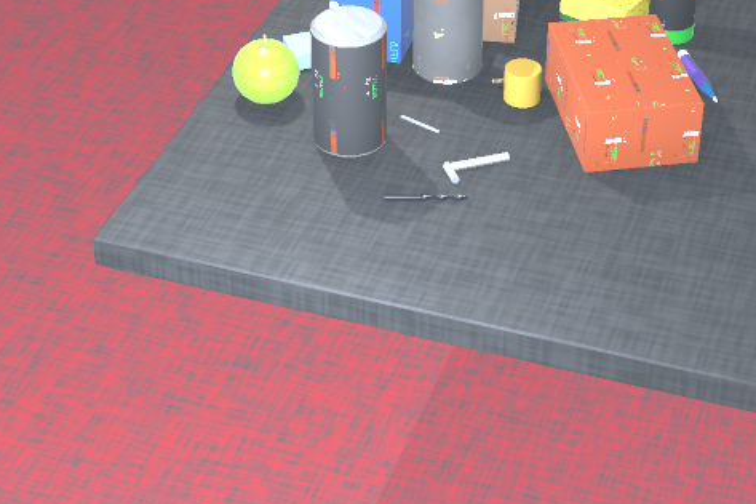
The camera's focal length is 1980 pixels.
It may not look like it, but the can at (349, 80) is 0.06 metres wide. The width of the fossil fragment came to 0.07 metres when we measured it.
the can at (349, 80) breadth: 0.06 metres
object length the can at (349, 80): 0.12 metres
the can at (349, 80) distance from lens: 1.6 metres
